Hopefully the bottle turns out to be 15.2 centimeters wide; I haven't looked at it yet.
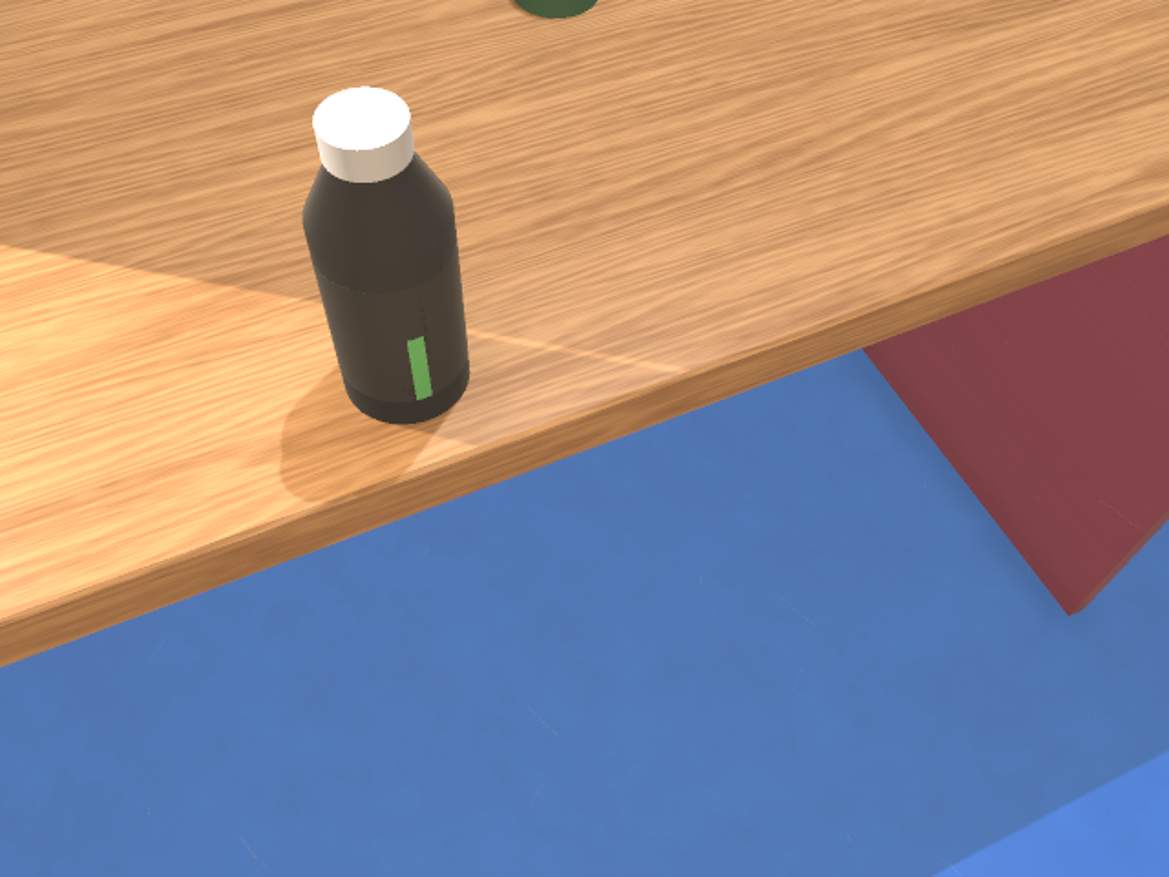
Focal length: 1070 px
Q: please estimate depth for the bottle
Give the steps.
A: Actual span ≈ 5.0 cm
Endpoints: (314, 273), (456, 237)
Span in pixels = √((456 - 314)² + (273 - 237)²) = 146 px
Depth = focal length · actual span / span in pixels = 1070 · 5.0 / 146 = 36.6 cm
